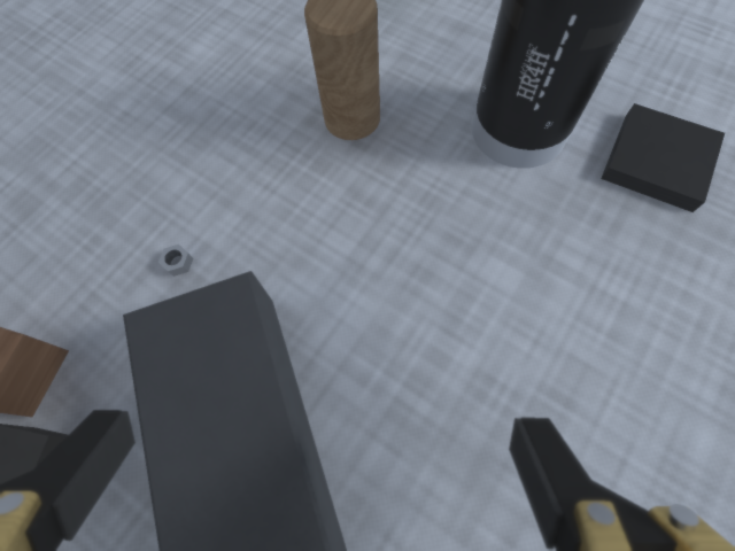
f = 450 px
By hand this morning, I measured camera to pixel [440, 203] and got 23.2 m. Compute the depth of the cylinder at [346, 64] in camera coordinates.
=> 20.2 cm from the camera.
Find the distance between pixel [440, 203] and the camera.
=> 23.2 m can't be right. It looks like about 23.2 cm.
